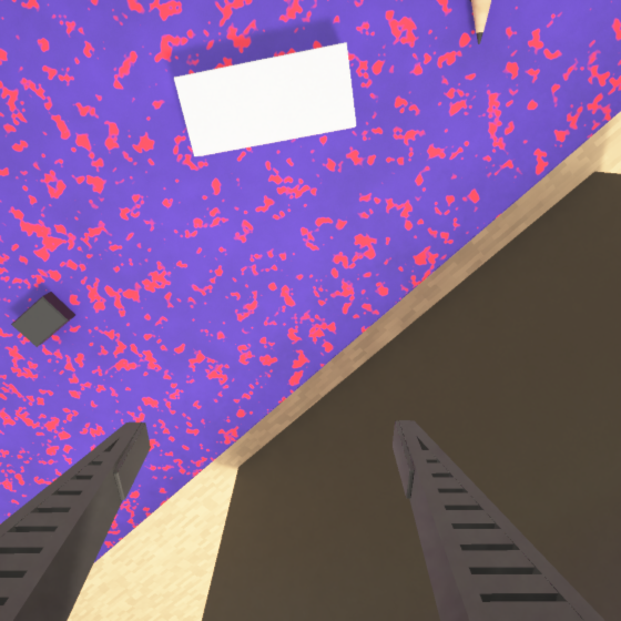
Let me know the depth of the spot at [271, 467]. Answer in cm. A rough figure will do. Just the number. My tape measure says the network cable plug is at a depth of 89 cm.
105
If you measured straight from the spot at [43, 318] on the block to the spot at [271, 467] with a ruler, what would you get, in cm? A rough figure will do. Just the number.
81
